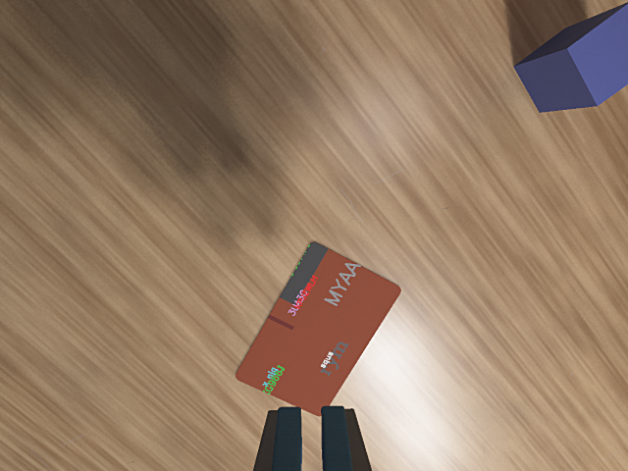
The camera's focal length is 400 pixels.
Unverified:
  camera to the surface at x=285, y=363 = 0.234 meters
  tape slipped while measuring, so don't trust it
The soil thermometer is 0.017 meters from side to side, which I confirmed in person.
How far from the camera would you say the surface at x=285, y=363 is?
0.214 meters
